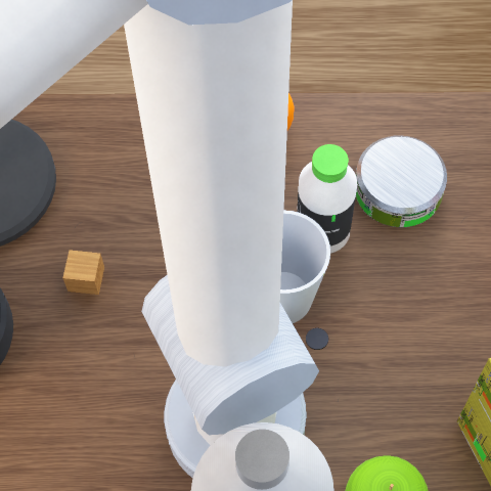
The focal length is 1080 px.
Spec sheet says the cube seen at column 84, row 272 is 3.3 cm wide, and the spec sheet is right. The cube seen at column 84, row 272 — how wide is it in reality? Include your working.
Real size = 3.3 cm (your figure)
There's nothing to calculate: the width is 3.3 cm.
